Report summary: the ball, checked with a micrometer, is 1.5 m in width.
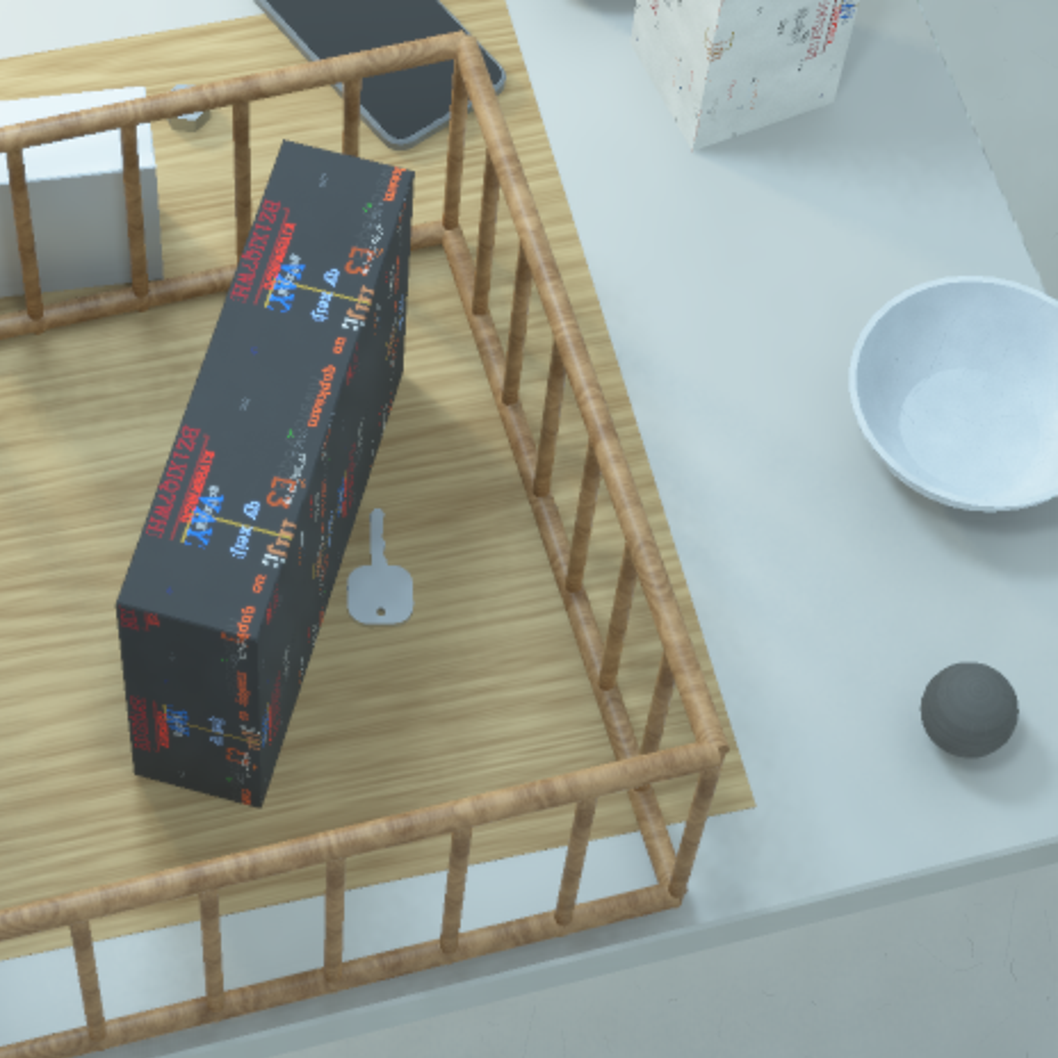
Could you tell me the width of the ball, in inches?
It looks closer to 1.5 inches, so I'd double-check that 1.5 m.
